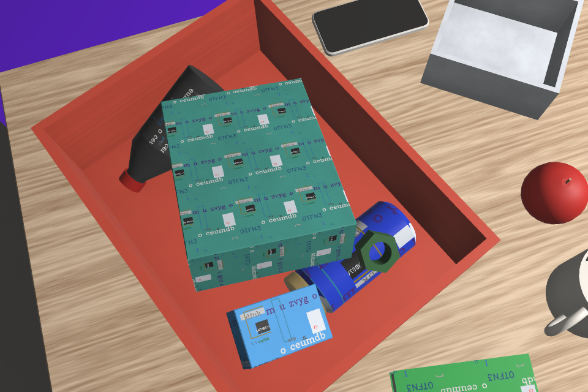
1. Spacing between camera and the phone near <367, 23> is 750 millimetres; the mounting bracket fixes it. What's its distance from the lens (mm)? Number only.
750
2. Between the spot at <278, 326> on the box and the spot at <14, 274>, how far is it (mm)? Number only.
402
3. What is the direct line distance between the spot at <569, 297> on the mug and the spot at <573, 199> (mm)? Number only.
103
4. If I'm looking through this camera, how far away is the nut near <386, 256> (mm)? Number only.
581
